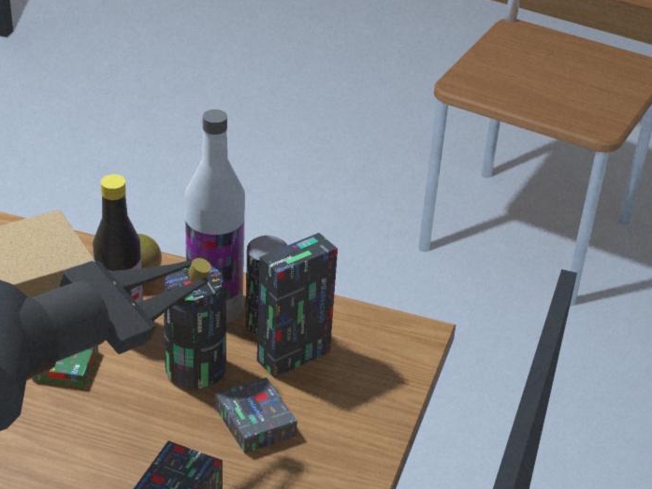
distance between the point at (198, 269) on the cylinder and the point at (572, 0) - 3.03 m.
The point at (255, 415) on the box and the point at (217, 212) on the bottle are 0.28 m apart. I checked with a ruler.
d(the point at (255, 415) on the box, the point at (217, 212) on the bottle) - 0.28 m.
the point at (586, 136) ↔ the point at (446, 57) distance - 1.35 m.
